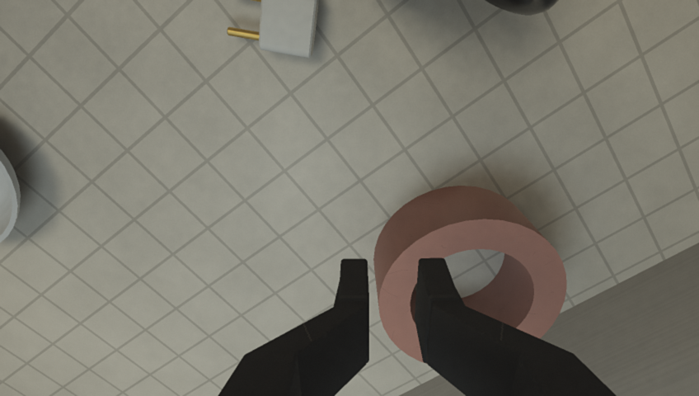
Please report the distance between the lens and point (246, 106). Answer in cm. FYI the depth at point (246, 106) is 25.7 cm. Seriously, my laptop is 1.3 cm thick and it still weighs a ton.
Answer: 25.7 cm
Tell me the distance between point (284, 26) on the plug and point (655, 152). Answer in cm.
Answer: 26.7 cm
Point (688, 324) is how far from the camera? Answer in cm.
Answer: 36.4 cm
